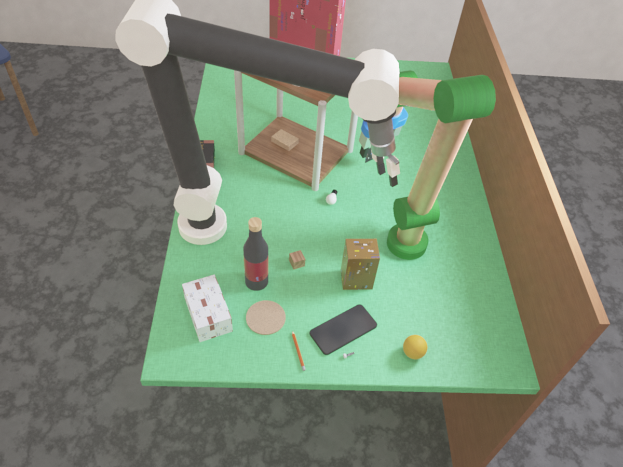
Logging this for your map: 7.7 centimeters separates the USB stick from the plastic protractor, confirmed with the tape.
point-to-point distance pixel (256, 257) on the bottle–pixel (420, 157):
73 centimeters
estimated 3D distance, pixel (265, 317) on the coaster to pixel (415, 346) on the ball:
37 centimeters
